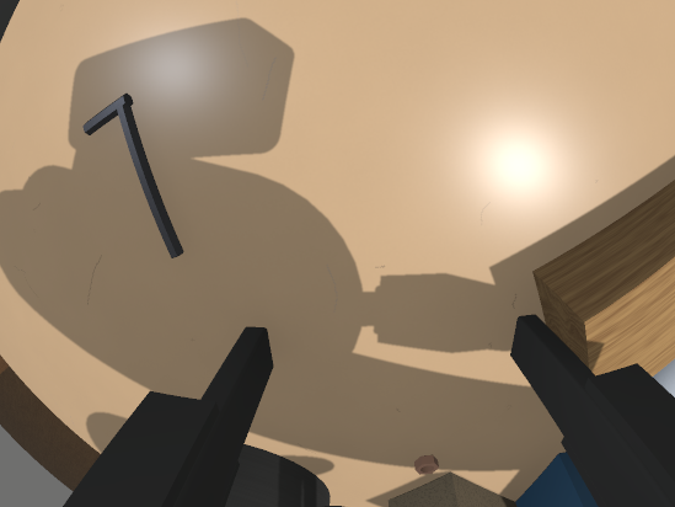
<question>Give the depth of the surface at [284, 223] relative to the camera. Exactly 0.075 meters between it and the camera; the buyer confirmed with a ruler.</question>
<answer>0.075 meters.</answer>
